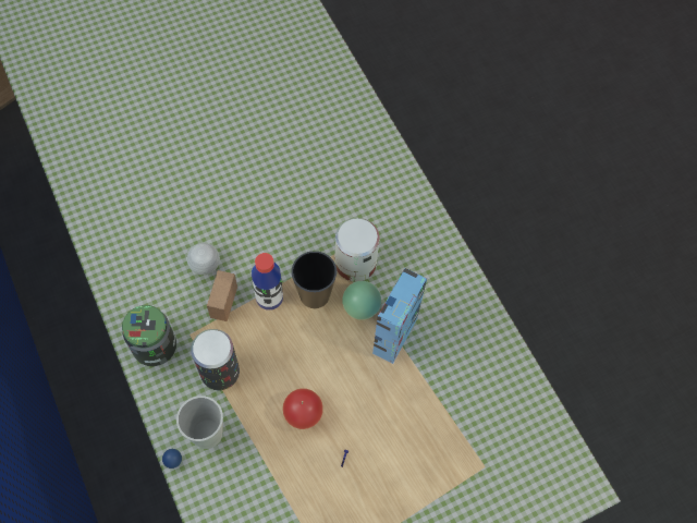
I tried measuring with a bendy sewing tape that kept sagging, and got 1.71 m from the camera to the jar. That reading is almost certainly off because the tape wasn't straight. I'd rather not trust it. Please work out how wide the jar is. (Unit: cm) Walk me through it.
Distance from the camera ≈ 143.1 cm
Opposite edges: (127, 346), (169, 325)
Size in the image = √((169 − 127)² + (346 − 325)²) = 47 px
Focal length ≈ 890 px
True size = distance from the camera × size in the image ÷ focal length = 143.1 × 47 ÷ 890 = 7.6 cm
